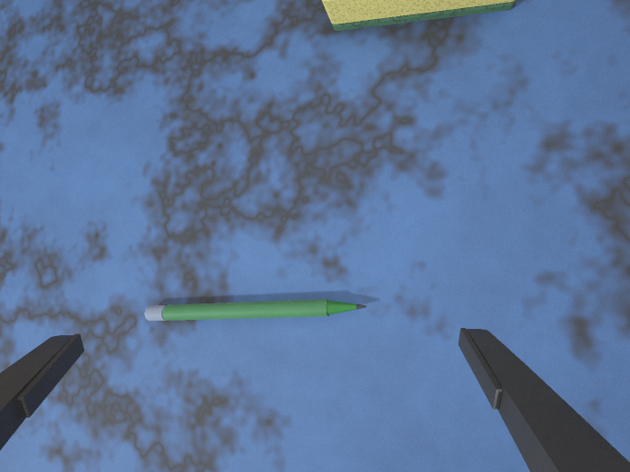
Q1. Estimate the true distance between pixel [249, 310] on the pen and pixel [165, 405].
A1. 0.09 metres.

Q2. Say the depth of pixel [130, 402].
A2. 0.276 metres.

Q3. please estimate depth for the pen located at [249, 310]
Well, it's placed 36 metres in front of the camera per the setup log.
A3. Roughly 0.247 metres. The 36 metres figure must have the wrong number or unit.

